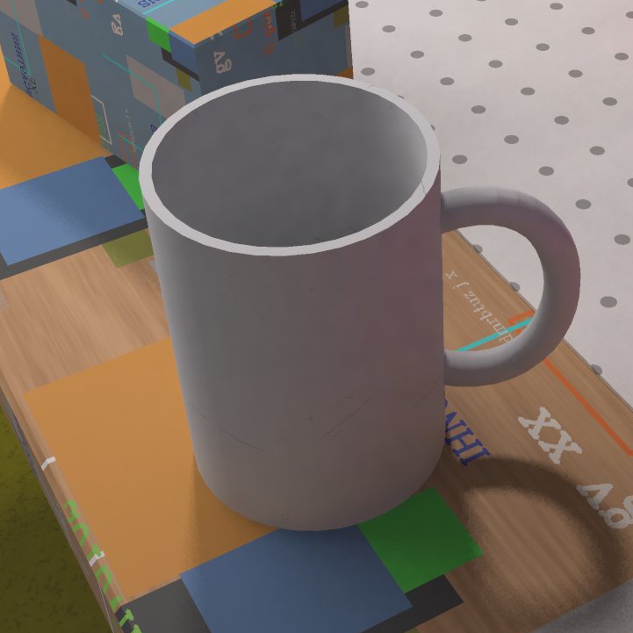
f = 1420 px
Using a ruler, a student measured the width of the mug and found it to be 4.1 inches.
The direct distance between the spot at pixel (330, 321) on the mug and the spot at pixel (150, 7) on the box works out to 6.3 inches.
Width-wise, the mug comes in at 4.1 inches.
